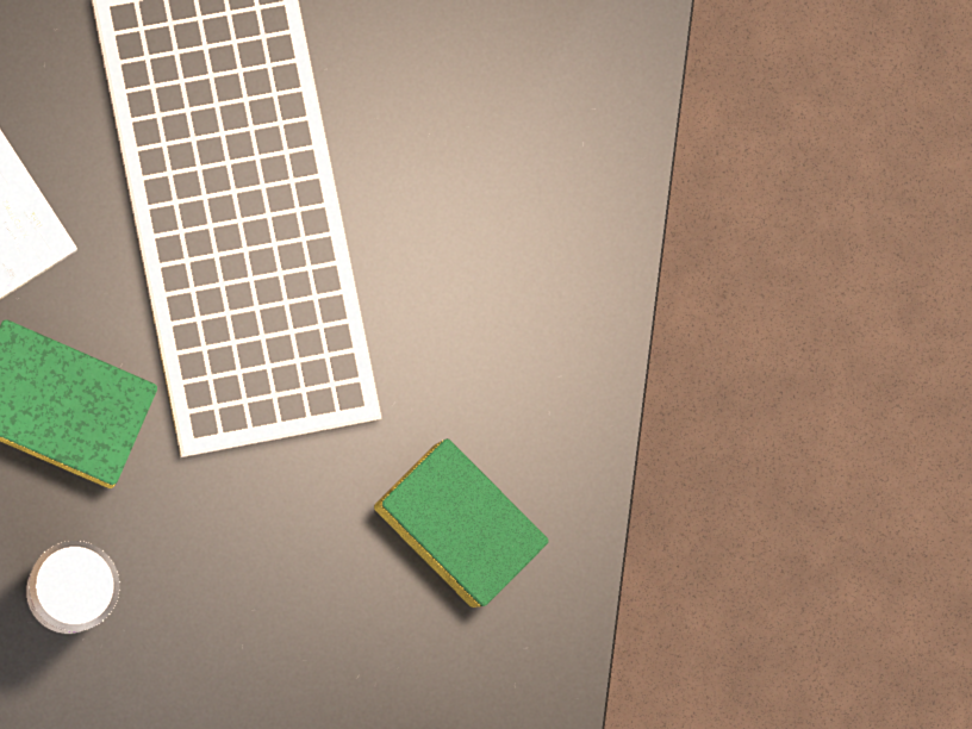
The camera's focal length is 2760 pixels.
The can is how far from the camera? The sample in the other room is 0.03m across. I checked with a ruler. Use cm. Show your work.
Physical size: about 5.3 cm
Edges: (27, 587), (118, 587)
Apparent size = 118 - 27 = 91 px
Depth = focal length * physical size / apparent size = 2760 * 5.3 / 91 = 160.7 cm
